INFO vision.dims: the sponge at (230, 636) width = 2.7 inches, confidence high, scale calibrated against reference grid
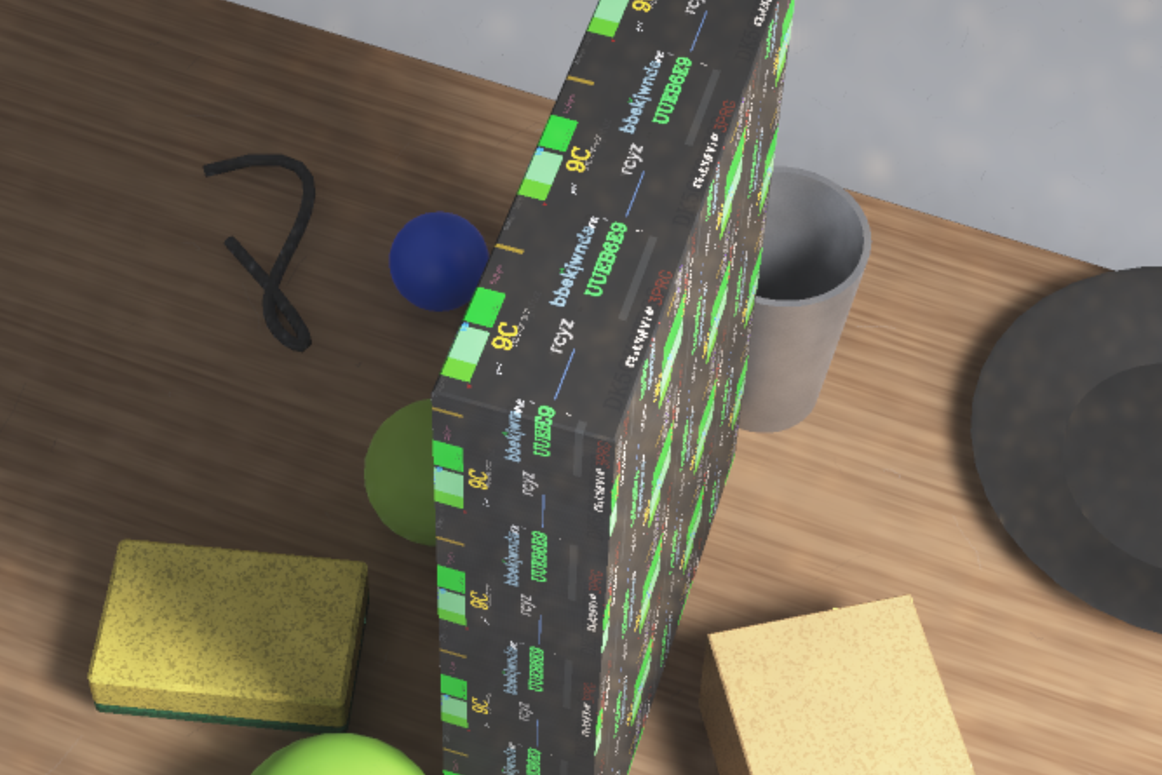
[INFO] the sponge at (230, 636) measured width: 2.7 inches
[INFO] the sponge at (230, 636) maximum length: 4 inches
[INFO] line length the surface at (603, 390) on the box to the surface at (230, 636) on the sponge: 12.7 inches
